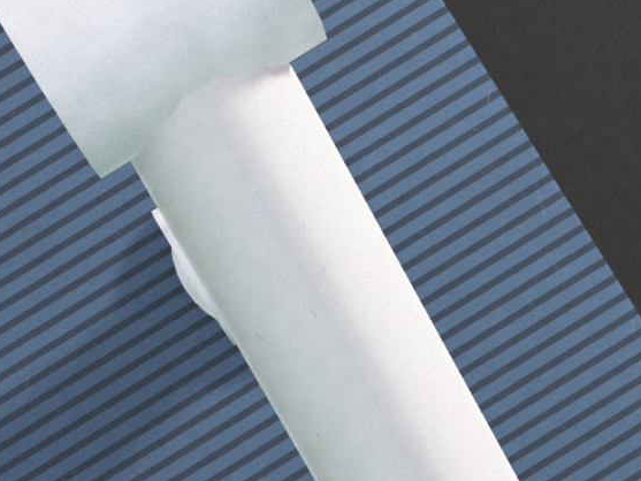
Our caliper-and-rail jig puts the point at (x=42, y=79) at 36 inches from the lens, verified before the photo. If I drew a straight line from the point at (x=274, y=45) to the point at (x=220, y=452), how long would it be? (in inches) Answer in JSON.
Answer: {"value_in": 31.9}
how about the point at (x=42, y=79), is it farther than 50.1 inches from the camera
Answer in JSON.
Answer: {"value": false}
